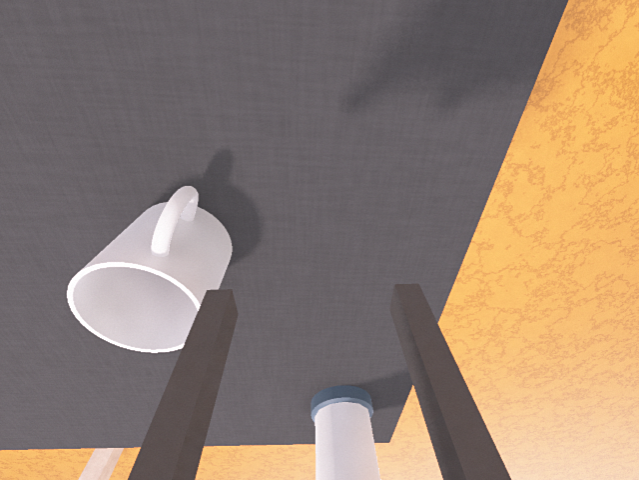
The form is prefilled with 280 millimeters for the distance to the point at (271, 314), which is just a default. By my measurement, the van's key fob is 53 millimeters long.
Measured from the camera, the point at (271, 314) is 312 millimeters away.
